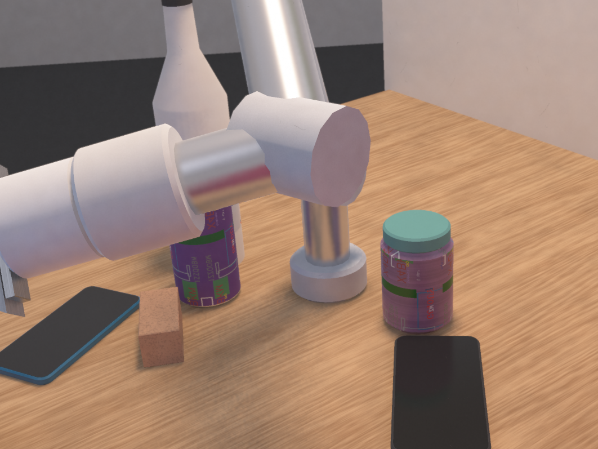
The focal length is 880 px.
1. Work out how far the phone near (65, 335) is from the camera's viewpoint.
33.3 inches.
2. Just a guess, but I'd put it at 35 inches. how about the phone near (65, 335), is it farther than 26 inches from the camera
Yes.
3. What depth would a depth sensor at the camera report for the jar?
31.1 inches.
